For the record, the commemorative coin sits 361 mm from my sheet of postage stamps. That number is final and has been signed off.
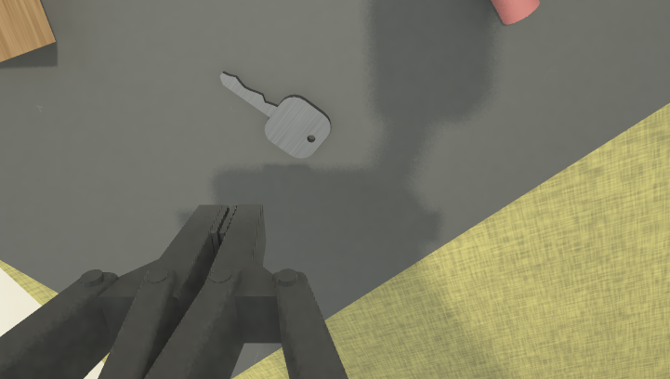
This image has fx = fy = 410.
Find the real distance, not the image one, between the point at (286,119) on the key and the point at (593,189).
163 mm.

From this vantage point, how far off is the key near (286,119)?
191 mm.

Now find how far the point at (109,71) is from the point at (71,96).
25 mm.

